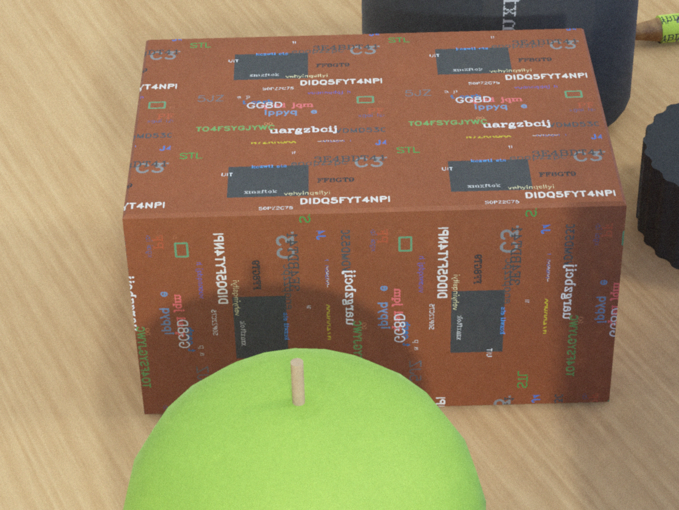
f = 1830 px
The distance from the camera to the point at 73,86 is 58.9 centimeters.
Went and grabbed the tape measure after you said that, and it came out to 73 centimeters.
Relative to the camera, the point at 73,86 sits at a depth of 73 centimeters.
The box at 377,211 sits 52.6 centimeters from the camera.
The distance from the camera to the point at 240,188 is 53.6 centimeters.
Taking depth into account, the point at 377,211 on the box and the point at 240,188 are 4.2 centimeters apart.
